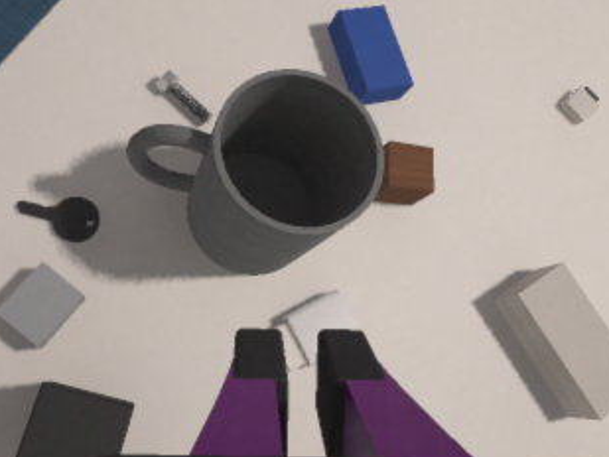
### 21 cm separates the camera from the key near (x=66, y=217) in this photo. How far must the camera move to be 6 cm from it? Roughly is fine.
15 cm

